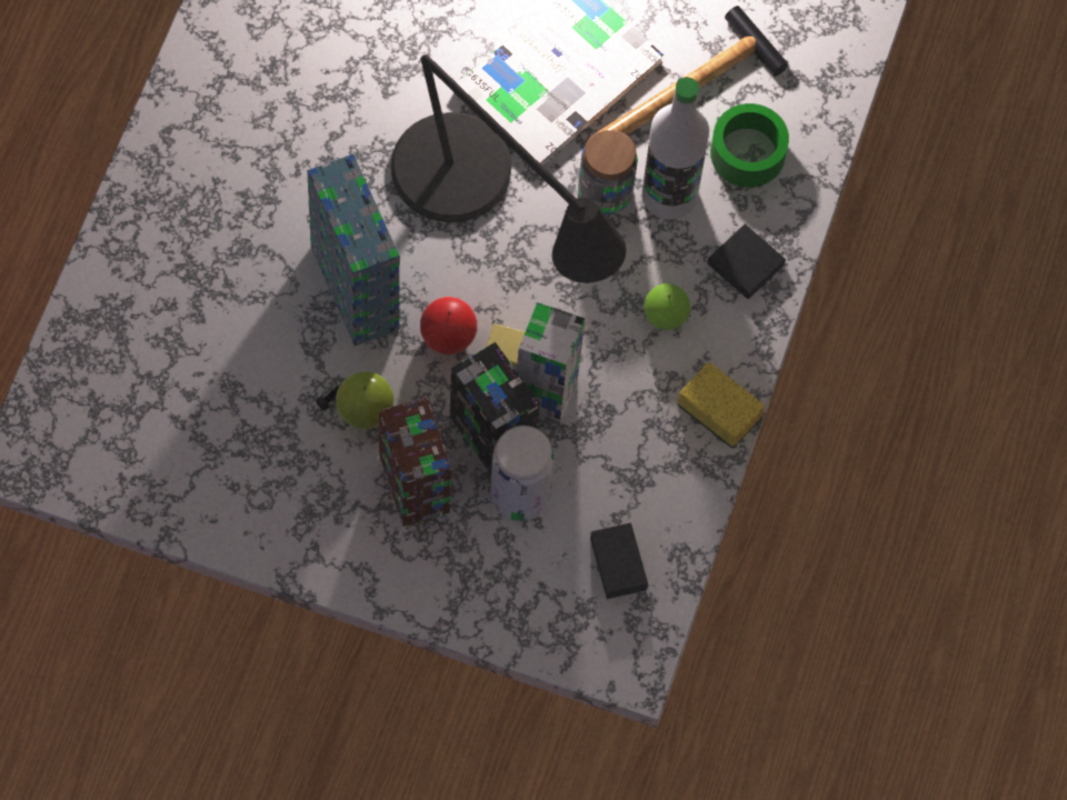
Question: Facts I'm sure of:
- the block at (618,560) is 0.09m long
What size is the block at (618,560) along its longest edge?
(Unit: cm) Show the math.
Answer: True span = 9.0 cm (your figure)
Answer: 9.0 cm
